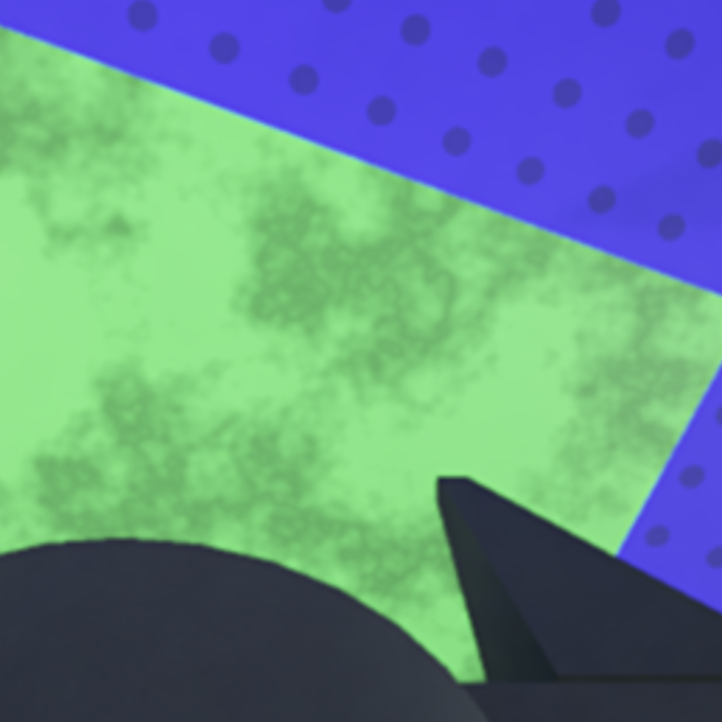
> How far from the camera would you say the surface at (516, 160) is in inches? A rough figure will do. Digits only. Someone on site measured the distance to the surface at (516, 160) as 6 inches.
6
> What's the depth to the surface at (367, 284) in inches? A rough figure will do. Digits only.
6
